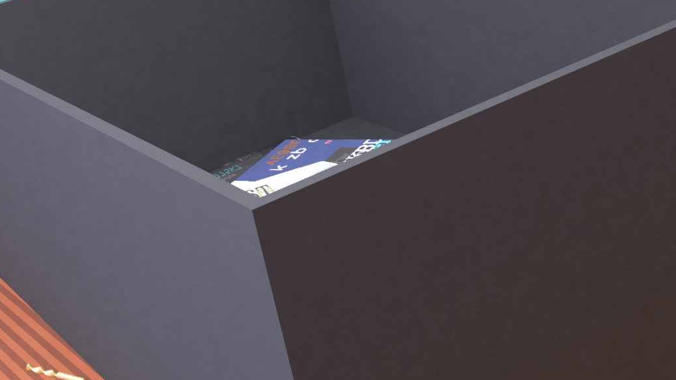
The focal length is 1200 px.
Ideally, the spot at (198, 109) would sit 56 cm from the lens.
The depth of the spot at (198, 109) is 112.7 cm.
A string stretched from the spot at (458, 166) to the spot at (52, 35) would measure 59.2 cm.
